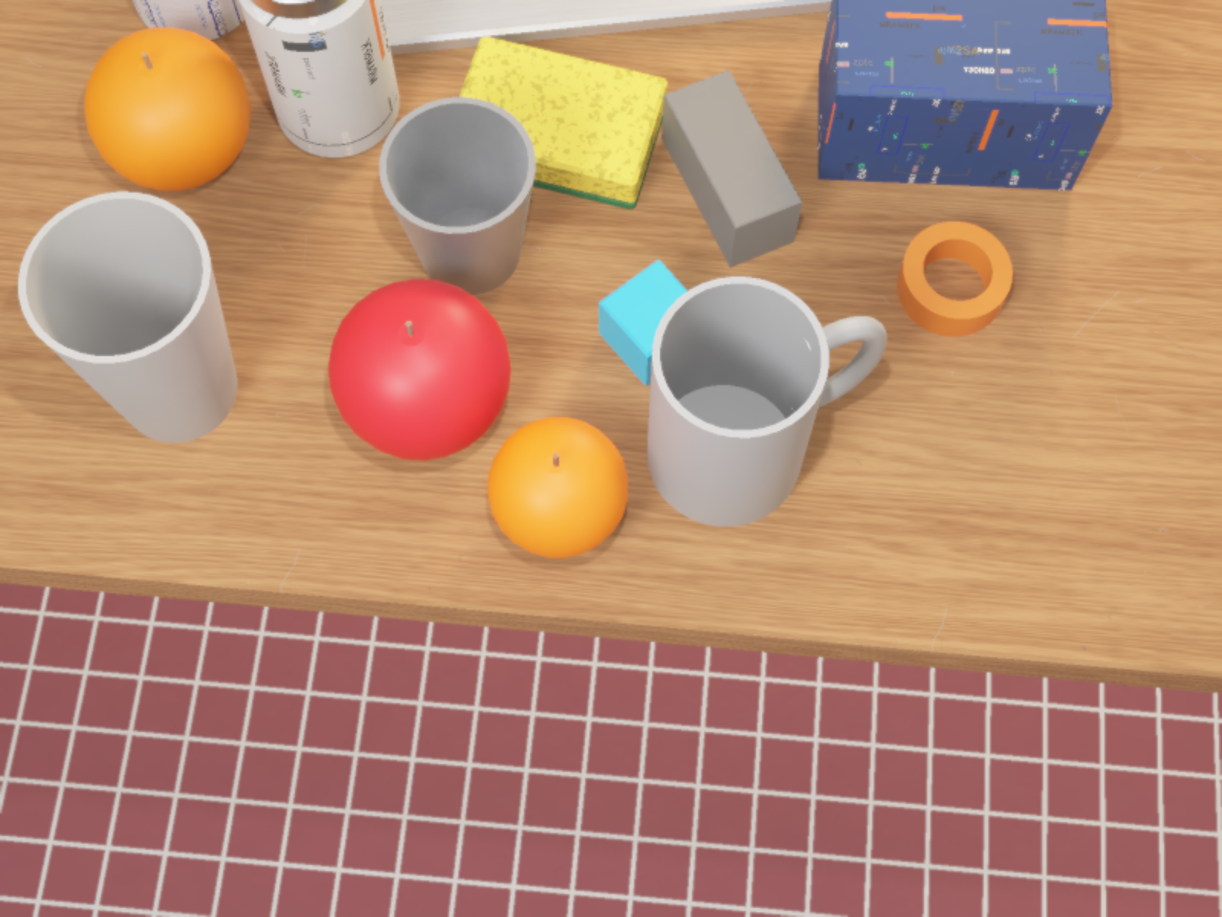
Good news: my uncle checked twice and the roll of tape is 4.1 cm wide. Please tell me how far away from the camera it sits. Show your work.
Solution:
Actual size ≈ 4.1 cm (given)
Edge pixels: (906, 255), (1003, 303)
Apparent size = √((1003 - 906)² + (303 - 255)²) = 108 px
Focal length ≈ 1750 px
Distance from the camera = focal length · actual size / apparent size = 1750 · 4.1 / 108 = 66.4 cm
